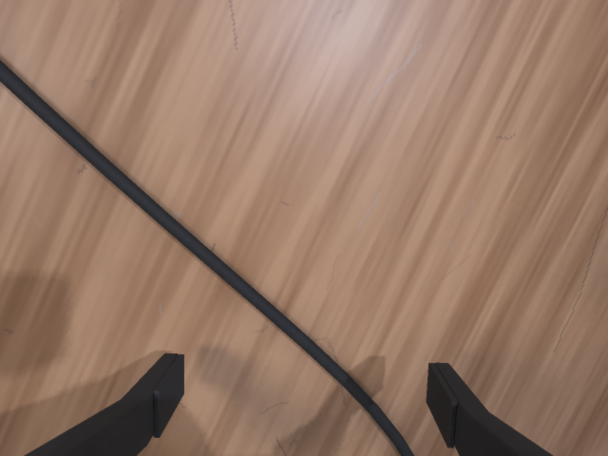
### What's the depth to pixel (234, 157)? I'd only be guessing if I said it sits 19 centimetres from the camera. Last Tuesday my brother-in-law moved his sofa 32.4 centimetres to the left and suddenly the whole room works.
15.8 centimetres

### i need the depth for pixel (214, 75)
15.3 centimetres

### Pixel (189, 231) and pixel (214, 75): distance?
5 centimetres

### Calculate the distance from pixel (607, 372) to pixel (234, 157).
17.9 centimetres

